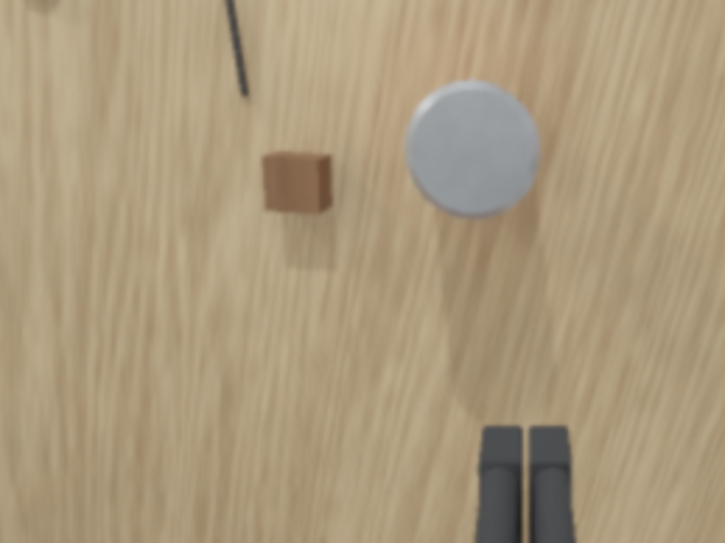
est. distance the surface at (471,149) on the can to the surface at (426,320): 18 centimeters
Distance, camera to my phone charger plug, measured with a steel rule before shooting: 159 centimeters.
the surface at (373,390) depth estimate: 50 centimeters
